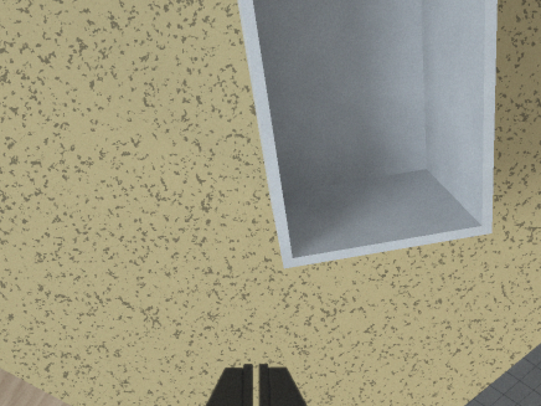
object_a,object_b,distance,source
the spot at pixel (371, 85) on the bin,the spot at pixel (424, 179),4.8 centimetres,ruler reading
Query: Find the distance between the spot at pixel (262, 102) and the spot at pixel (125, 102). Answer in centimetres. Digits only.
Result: 8.6
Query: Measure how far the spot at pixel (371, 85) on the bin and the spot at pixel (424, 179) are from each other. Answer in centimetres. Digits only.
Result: 4.8
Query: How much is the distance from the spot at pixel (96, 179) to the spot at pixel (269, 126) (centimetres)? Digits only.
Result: 10.7
